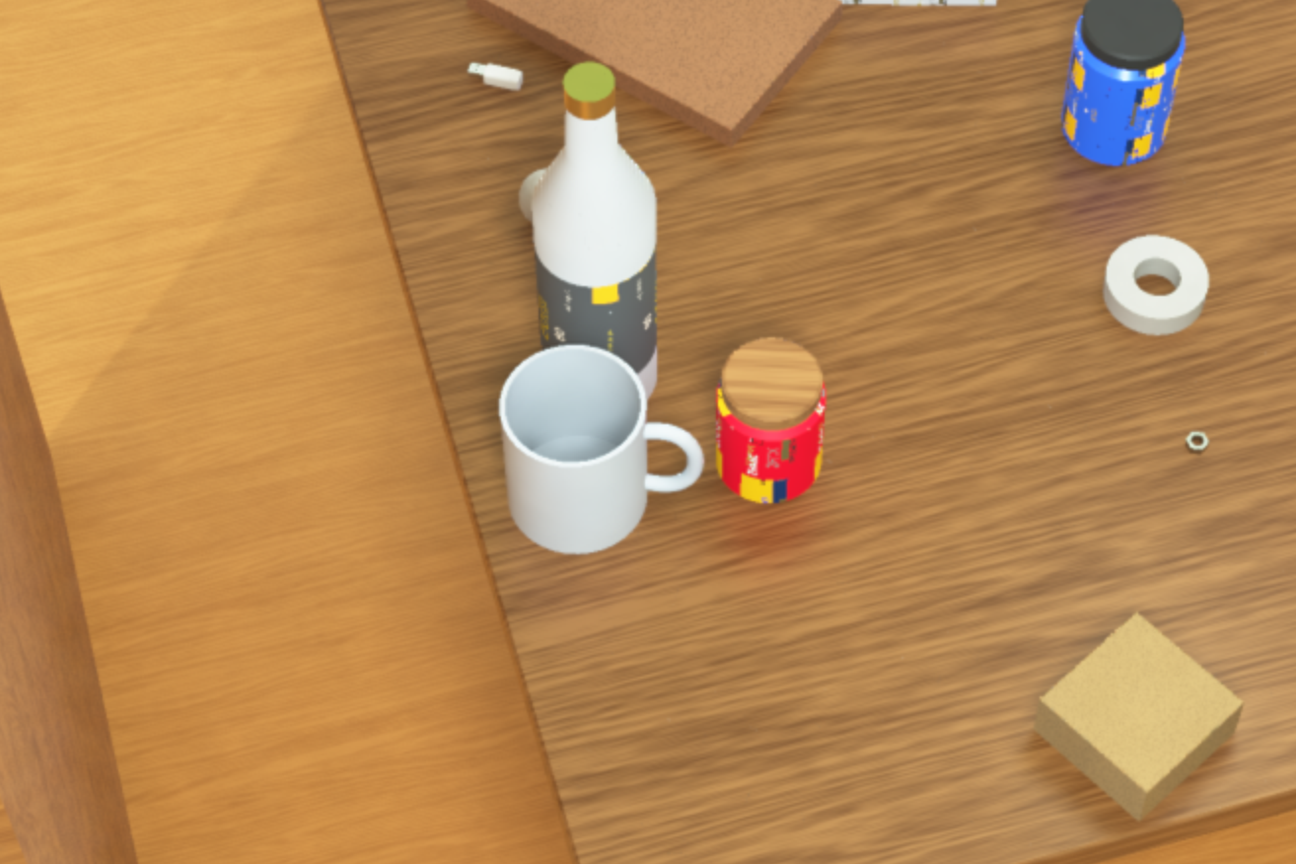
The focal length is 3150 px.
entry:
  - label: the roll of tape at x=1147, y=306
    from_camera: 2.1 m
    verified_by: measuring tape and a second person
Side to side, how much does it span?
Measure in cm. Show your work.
Distance = 210.0 cm (from the question)
Edges: (1105, 274), (1203, 296)
Apparent size = sqrt((1203 - 1105)^2 + (296 - 274)^2) = 100 px
Actual size = distance * apparent size / focal length = 210.0 * 100 / 3150 = 6.7 cm
